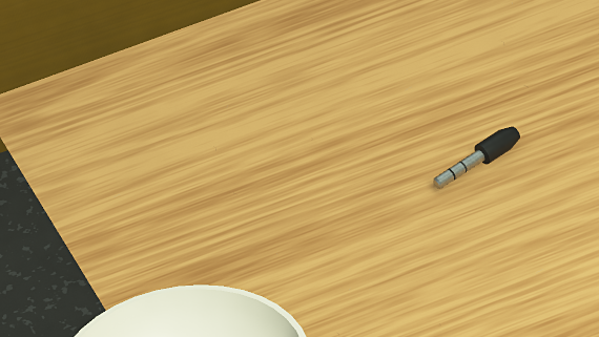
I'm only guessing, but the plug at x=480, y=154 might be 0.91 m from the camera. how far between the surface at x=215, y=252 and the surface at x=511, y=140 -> Approximately 0.16 m.
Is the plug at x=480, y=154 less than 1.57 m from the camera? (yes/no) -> no
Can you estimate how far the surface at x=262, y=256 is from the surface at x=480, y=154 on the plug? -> Just about 0.12 m.
